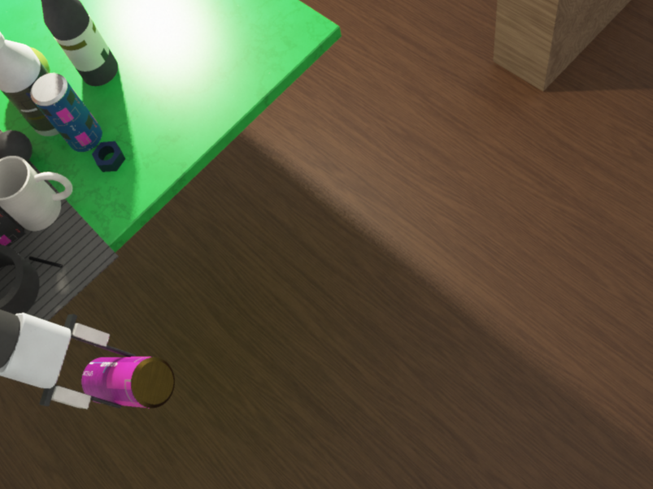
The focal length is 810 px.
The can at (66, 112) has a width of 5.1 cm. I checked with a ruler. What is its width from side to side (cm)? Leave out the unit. 5.1
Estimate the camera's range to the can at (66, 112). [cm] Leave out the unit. 110
